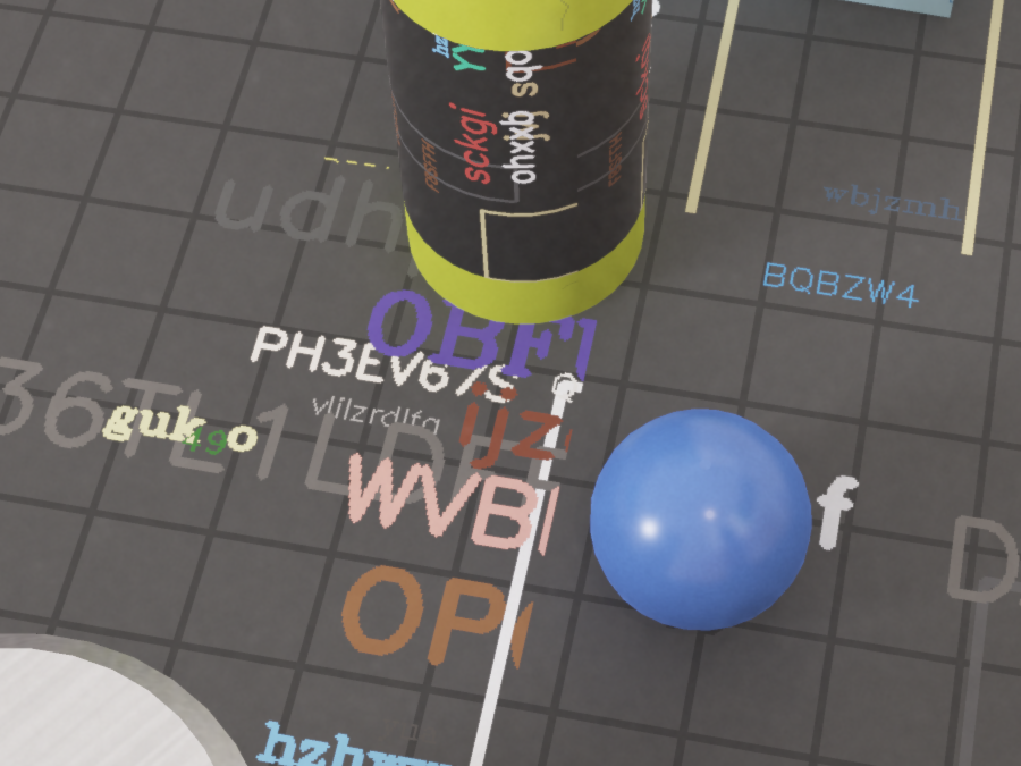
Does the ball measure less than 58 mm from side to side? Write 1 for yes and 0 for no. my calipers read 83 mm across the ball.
0

